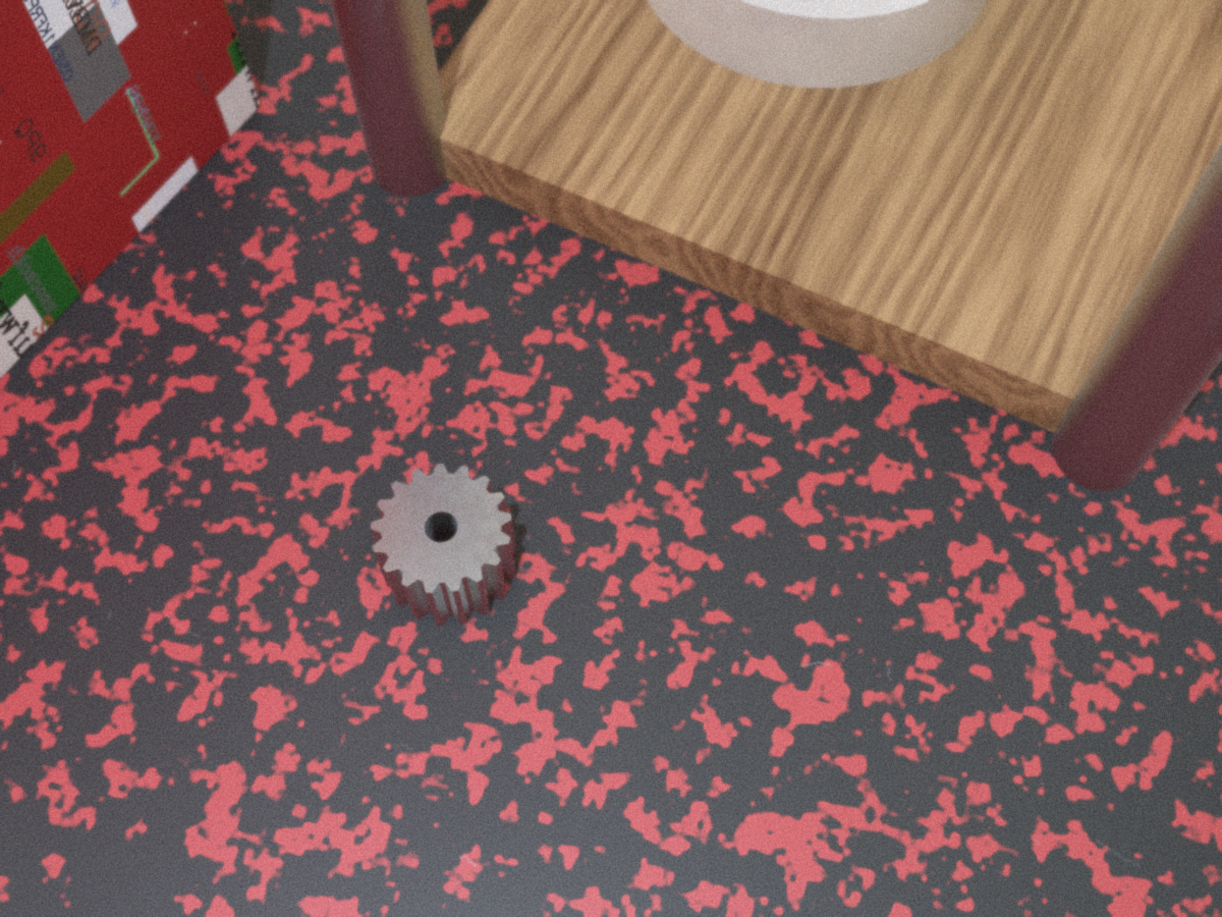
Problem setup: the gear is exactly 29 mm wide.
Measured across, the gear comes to 29 mm.
